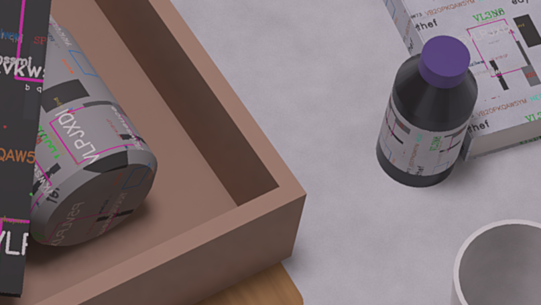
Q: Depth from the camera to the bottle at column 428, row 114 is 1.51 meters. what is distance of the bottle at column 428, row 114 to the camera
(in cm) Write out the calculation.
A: Distance from the camera ≈ 151.0 cm (as stated)
Answer: 151.0 cm
